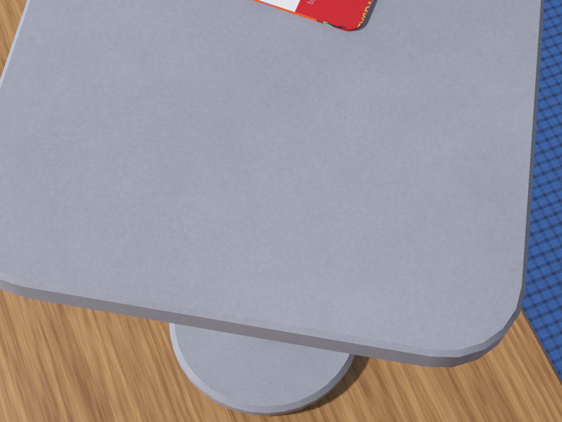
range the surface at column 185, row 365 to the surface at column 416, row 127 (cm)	21
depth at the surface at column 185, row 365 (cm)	39
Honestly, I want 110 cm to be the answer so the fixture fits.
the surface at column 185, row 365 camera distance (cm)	39
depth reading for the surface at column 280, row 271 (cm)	19
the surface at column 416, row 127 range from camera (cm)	20
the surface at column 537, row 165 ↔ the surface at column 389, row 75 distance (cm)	114
